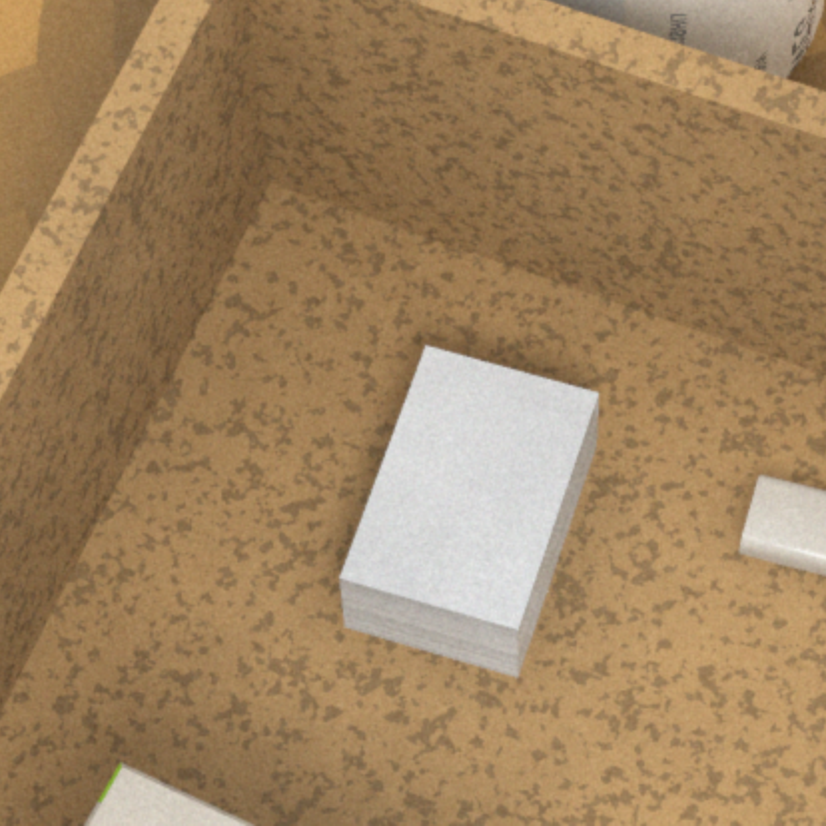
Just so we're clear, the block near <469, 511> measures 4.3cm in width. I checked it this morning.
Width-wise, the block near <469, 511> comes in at 4.3cm.
